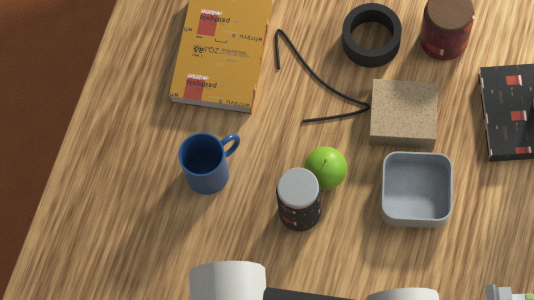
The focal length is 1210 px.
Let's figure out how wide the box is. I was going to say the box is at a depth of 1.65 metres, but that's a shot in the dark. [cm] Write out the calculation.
Distance from the camera ≈ 204.1 cm
Endpoints: (371, 112), (436, 115)
Size in pixels = √((436 - 371)² + (115 - 112)²) = 65 px
Physical size = distance from the camera × size in pixels / focal length = 204.1 × 65 / 1210 = 11.0 cm
